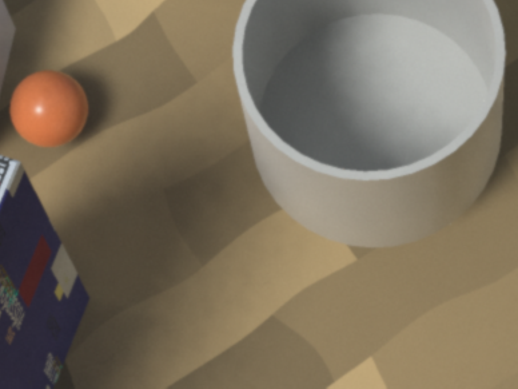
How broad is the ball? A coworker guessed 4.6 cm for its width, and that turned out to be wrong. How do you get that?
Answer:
Depth ≈ 89.5 cm
Edge pixels: (11, 108), (87, 108)
Apparent span = 87 - 11 = 76 px
Focal length ≈ 2540 px
True span = depth · apparent span / focal length = 89.5 · 76 / 2540 = 2.7 cm
